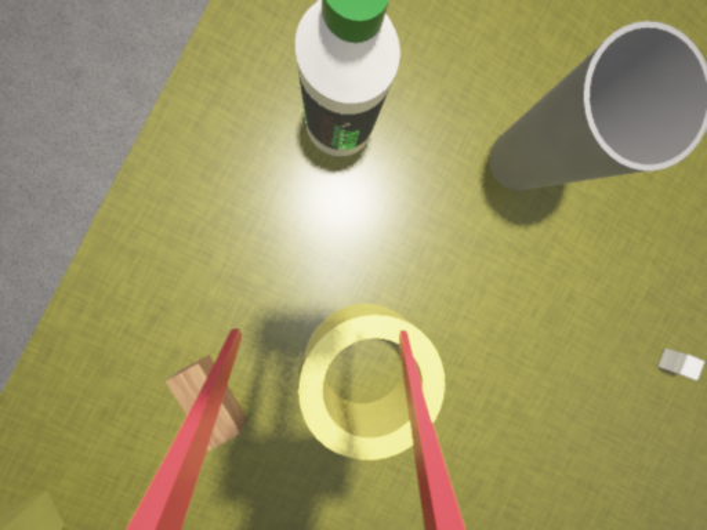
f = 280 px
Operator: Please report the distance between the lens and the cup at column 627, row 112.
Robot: about 19.6 centimetres
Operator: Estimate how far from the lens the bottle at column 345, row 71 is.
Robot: about 14.4 centimetres
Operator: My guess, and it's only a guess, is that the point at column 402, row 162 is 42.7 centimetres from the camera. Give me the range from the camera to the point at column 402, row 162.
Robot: about 25.1 centimetres
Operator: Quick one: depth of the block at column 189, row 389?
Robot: about 22 centimetres
